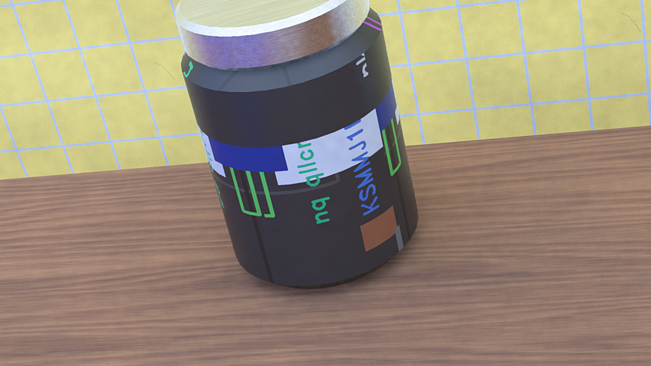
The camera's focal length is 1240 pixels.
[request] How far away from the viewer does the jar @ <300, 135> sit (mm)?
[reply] 393 mm
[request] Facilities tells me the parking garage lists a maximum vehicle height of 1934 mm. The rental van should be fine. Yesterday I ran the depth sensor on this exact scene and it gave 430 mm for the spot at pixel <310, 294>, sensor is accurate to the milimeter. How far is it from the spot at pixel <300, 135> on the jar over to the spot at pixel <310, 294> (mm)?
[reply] 65 mm
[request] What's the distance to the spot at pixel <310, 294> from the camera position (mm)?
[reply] 430 mm
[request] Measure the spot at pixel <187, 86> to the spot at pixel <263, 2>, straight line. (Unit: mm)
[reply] 39 mm
